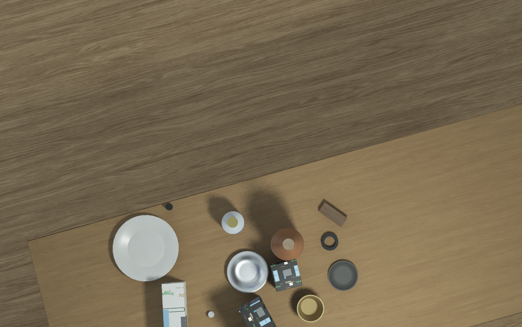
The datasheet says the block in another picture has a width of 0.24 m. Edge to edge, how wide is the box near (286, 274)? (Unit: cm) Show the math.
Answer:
Depth ~ 299.5 cm
Opposite edges: (273, 277), (298, 271)
Apparent size = sqrt((298 - 273)**2 + (277 - 271)**2) = 26 px
Focal length ~ 1110 px
True size = depth * apparent size / focal length = 299.5 * 26 / 1110 = 7.0 cm
